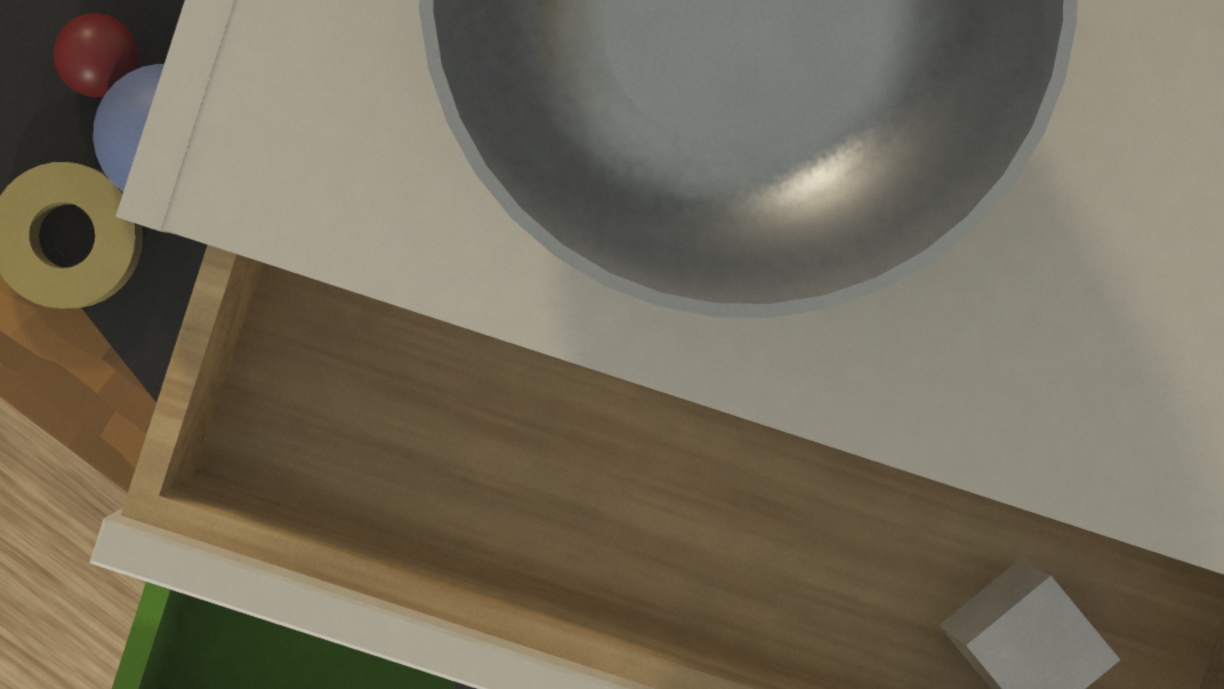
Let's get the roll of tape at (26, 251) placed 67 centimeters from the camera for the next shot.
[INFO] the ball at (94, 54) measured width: 4 centimeters
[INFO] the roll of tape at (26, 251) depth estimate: 86 centimeters
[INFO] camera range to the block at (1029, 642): 50 centimeters
